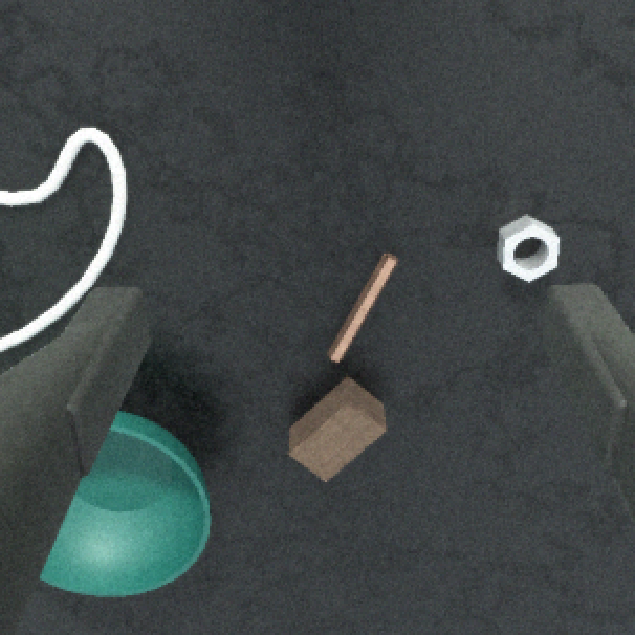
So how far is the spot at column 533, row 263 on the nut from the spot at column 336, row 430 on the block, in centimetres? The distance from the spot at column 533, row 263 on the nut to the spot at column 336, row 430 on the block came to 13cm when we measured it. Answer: 13
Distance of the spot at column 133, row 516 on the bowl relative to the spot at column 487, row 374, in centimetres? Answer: 21.7
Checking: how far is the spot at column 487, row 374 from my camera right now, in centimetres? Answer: 39.1
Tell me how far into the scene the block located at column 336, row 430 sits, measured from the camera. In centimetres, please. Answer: 37.8
